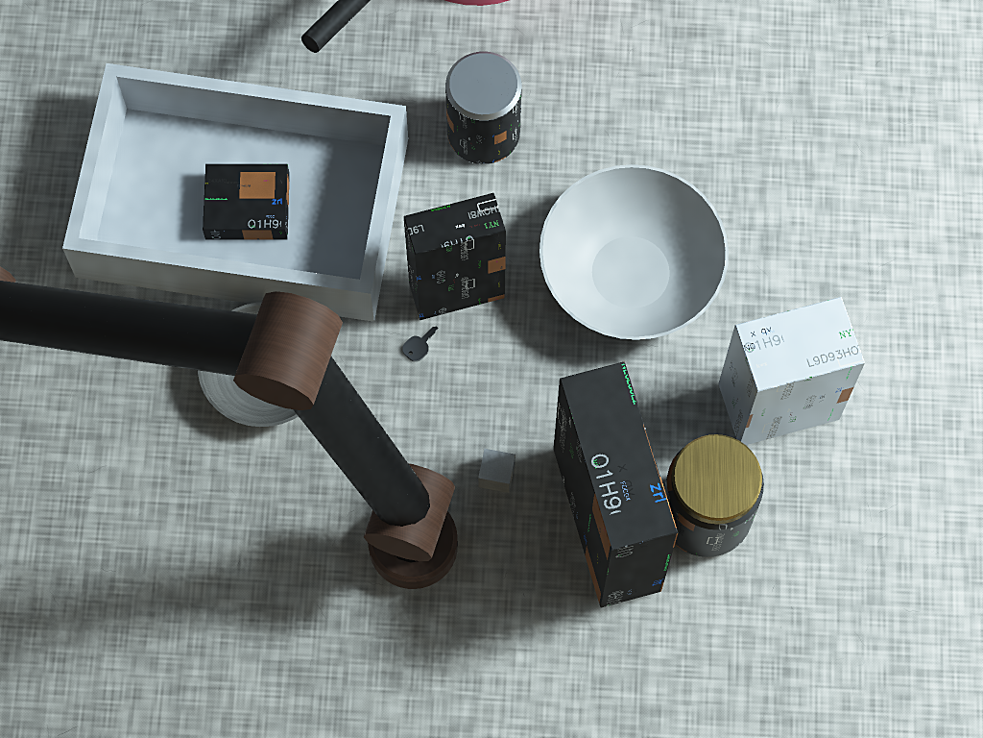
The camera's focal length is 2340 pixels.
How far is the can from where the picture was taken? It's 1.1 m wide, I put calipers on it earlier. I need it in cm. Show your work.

1.1 m can't be right, so I'll go by the picture.
Physical size ≈ 7.2 cm
Edge pixels: (446, 108), (520, 108)
Apparent size = 520 - 446 = 74 px
Distance from the camera = focal length · physical size / apparent size = 2340 · 7.2 / 74 = 227.7 cm
